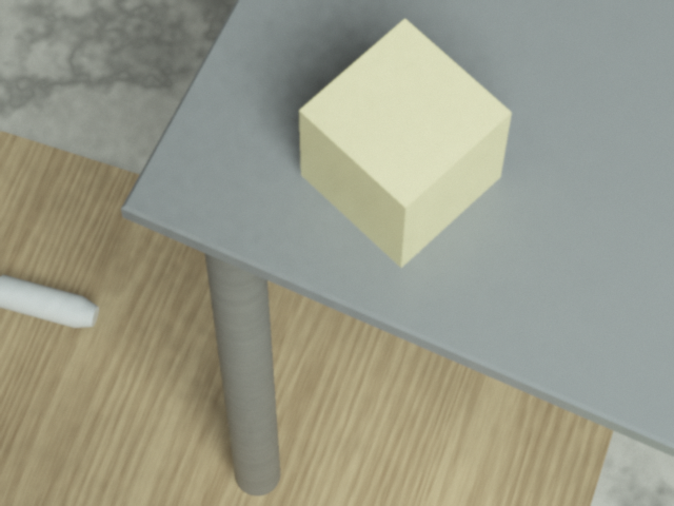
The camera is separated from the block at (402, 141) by 56.2 cm.
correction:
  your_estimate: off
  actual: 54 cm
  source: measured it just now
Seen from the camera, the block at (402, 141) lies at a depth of 54 cm.
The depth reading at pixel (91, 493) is 81.3 cm.
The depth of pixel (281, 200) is 57.5 cm.
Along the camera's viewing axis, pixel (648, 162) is 58 cm out.
